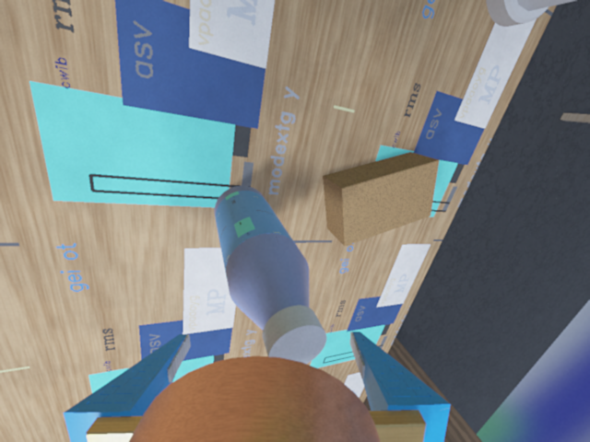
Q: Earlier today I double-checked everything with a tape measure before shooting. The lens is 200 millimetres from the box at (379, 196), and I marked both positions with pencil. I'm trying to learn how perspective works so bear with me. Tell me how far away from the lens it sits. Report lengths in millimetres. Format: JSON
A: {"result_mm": 200}
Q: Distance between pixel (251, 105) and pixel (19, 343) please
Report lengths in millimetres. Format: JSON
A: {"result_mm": 244}
